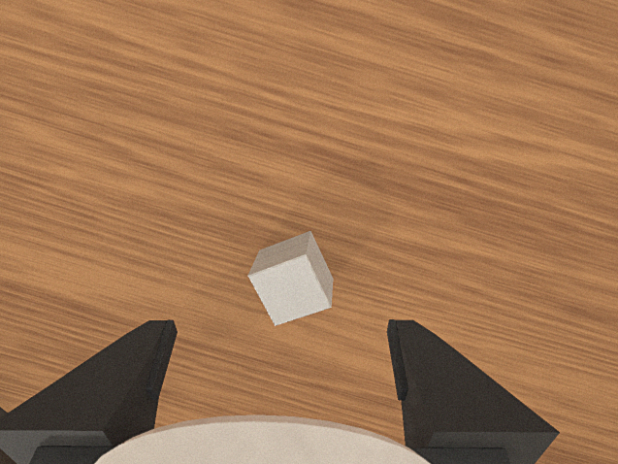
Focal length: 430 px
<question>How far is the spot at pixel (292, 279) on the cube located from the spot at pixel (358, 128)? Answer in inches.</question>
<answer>around 2.8 in</answer>
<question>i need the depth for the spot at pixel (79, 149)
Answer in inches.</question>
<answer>around 8 in</answer>
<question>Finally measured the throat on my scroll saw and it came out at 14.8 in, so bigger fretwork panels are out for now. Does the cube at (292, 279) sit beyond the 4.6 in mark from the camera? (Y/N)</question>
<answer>Y</answer>
